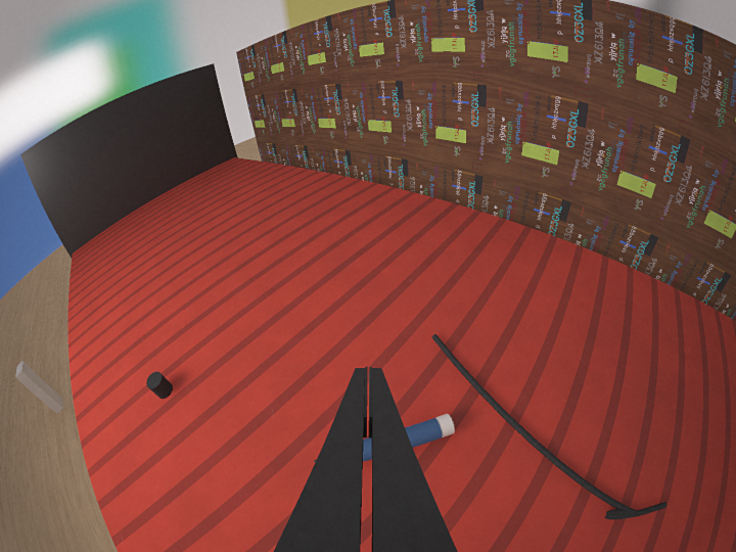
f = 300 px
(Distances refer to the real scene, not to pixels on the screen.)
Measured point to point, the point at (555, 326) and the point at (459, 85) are 18 inches apart.
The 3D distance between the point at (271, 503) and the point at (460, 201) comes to 25 inches.
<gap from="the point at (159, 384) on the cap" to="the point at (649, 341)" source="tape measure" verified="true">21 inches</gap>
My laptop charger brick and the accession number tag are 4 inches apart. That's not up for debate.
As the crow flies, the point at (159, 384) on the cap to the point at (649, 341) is 21 inches.
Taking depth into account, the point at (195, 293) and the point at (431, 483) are 15 inches apart.
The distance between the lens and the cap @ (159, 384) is 10 inches.
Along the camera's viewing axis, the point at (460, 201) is 24 inches out.
